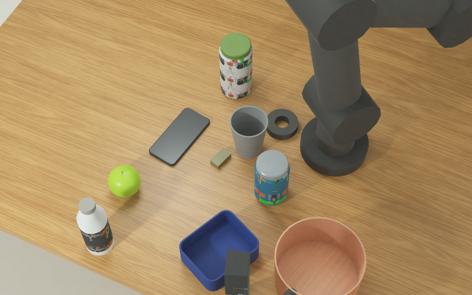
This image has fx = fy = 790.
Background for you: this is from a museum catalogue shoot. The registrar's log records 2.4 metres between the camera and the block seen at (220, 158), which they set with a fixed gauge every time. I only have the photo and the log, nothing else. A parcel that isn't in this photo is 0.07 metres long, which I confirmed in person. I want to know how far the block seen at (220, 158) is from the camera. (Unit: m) The depth is 2.4 m.
